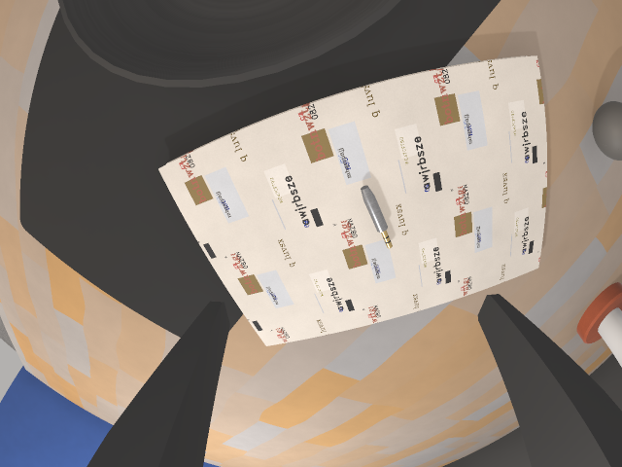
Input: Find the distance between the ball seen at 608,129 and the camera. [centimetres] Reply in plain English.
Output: 10.7 centimetres, roughly.
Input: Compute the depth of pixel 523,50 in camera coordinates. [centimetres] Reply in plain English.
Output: About 11.5 centimetres.
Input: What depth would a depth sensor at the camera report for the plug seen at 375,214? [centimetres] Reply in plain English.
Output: About 15.4 centimetres.
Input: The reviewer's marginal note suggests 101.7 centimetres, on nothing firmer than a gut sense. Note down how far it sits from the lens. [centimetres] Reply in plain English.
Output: The camera is 15.4 centimetres from the plug seen at 375,214.
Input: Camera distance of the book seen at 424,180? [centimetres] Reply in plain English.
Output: The depth is 15 centimetres.
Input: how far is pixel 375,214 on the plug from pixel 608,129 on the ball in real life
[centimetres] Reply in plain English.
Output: Straight line: 17.7 centimetres.
